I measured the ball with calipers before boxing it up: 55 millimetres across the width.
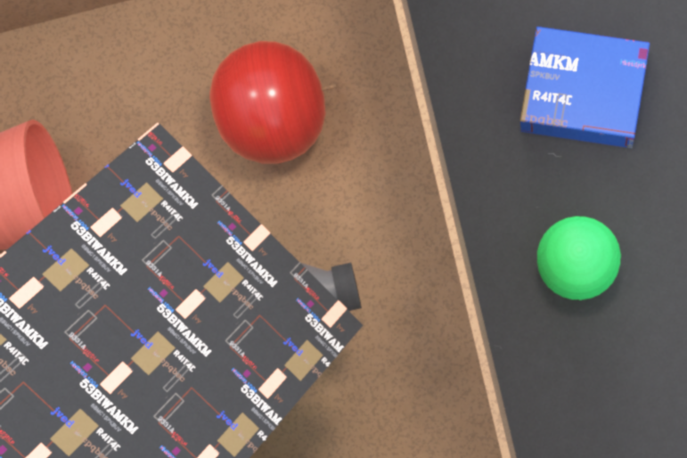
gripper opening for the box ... 80 millimetres
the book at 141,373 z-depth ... 714 millimetres
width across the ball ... 55 millimetres
